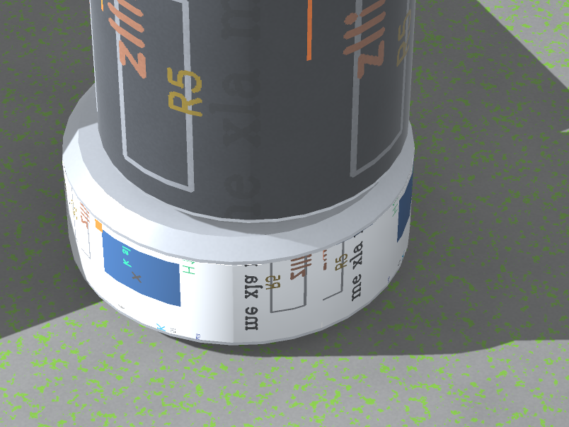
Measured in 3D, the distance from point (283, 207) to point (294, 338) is 3.9 cm.
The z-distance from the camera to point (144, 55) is 47.1 cm.
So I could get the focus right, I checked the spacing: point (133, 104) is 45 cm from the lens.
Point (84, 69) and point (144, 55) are 11.9 cm apart.
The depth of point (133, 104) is 45 cm.
